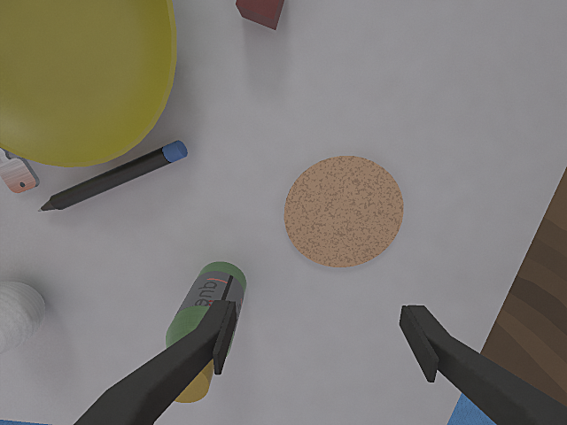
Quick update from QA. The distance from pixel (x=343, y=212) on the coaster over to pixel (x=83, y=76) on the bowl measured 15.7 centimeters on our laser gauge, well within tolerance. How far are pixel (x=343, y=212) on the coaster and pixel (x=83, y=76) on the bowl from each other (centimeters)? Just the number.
15.7
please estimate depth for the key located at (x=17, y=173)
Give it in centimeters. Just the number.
16.3
